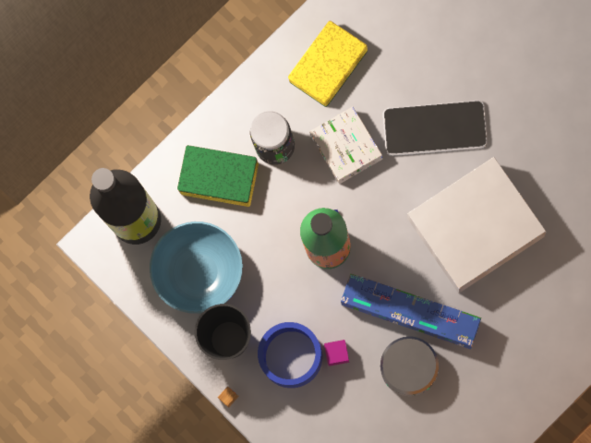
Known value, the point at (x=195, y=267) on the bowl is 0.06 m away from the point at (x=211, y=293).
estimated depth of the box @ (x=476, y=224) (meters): 3.58
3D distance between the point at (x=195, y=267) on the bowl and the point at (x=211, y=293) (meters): 0.06
